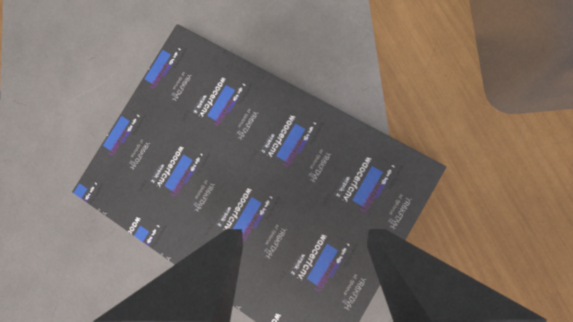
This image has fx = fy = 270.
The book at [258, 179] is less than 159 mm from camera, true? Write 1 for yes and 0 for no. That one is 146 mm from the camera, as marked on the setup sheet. 1
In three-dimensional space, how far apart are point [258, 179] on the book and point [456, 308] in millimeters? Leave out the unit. 103
